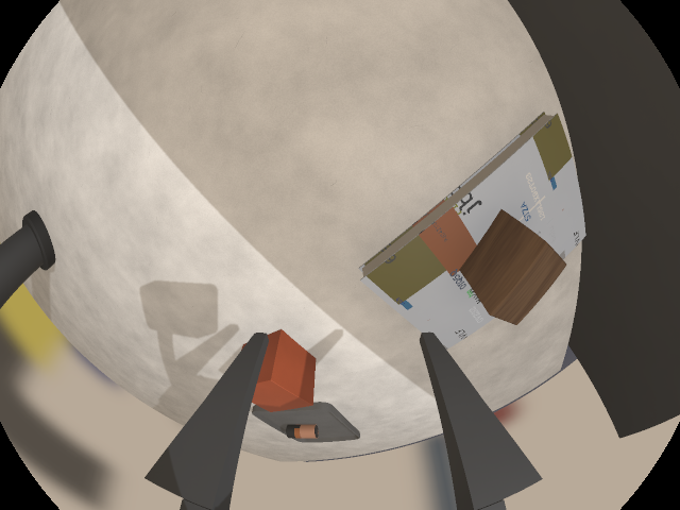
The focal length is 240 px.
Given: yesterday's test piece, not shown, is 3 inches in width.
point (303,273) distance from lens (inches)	6
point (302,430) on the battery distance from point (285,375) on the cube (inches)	9
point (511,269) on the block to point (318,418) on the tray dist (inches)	14
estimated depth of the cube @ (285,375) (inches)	7
